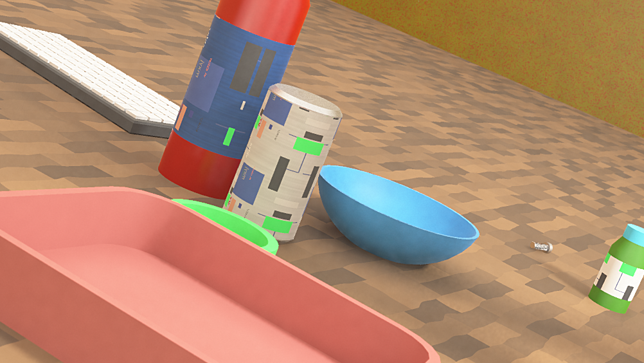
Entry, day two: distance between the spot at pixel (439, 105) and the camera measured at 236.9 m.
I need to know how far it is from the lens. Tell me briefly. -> I think there's been a mix-up: it looks like 236.9 cm, not 236.9 m.
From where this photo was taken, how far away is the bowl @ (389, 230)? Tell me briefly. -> I'd estimate 109 cm.
